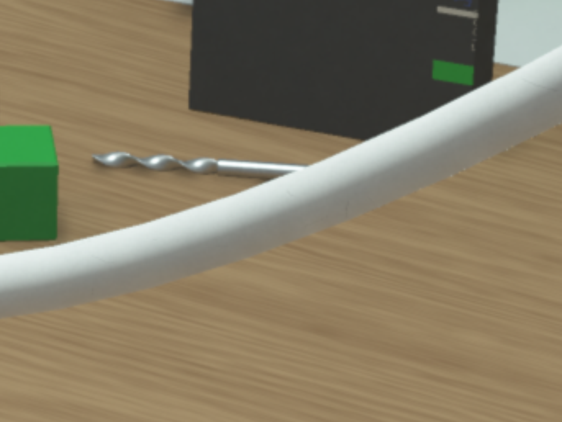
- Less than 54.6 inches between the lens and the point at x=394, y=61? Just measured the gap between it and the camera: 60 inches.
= no
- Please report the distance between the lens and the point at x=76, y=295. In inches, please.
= 40.8
